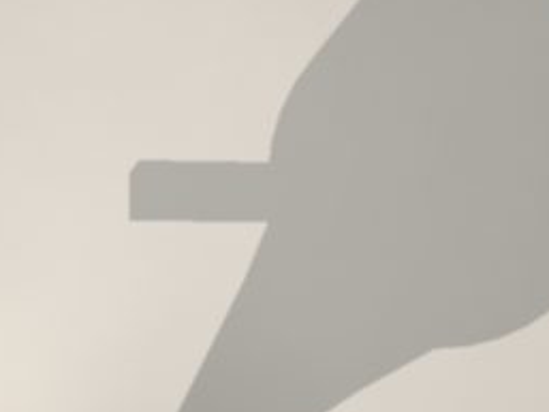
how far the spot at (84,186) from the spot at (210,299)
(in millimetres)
37 mm

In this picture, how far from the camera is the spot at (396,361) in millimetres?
137 mm

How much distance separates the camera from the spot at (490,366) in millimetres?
141 mm

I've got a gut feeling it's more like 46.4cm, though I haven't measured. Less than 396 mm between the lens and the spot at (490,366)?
Yes

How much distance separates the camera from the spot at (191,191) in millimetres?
126 mm

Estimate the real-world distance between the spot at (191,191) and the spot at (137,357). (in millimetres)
38 mm

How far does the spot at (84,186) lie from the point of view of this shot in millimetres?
122 mm

